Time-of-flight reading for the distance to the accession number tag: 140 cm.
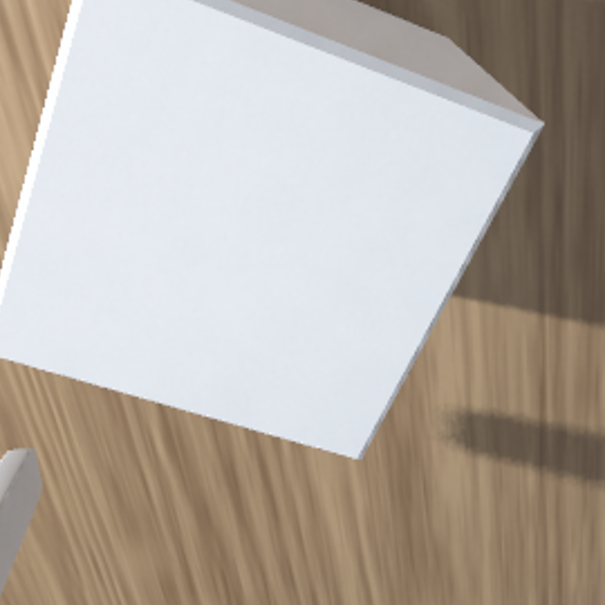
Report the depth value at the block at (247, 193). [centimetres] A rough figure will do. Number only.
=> 7
